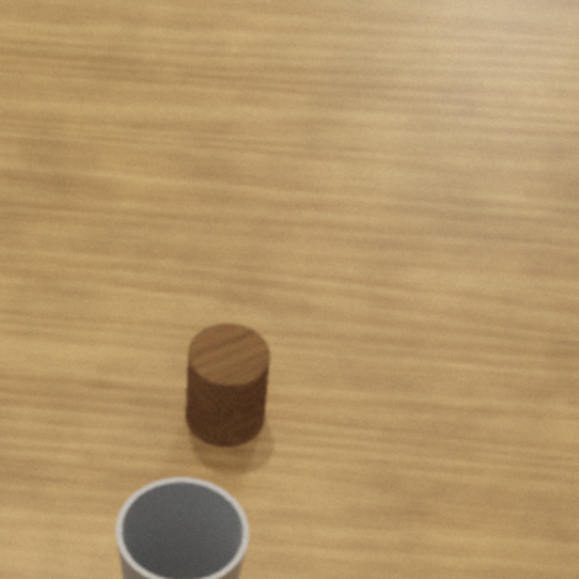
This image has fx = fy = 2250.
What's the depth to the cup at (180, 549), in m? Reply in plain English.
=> Seen from the camera, the cup at (180, 549) lies at a depth of 1.24 m.
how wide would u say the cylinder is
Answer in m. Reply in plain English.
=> The physical width of the cylinder comes out to 0.05 m.
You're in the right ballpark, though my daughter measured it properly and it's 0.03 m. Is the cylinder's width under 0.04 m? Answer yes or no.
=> yes
